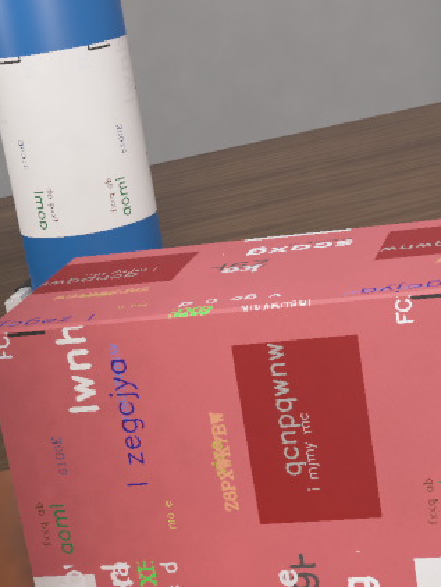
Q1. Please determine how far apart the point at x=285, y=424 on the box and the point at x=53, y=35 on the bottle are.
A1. 327mm

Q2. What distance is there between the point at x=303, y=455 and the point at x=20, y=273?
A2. 463mm

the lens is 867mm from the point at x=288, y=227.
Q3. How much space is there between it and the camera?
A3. 867mm

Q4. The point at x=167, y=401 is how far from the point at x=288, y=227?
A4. 478mm

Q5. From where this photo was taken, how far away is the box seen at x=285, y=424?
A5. 390mm

